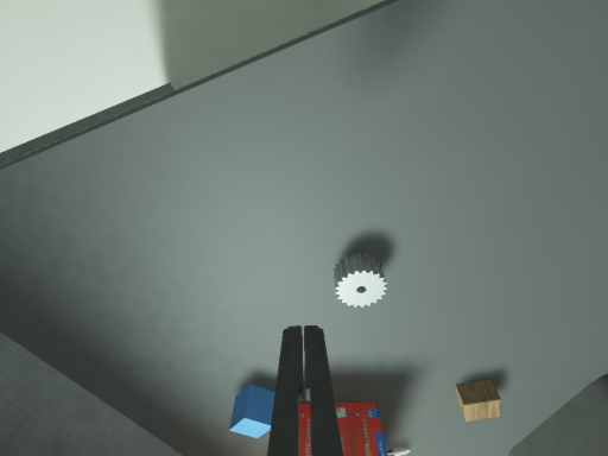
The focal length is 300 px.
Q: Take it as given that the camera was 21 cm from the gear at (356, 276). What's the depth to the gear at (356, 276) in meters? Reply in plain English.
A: The camera is separated from the gear at (356, 276) by 0.21 m.
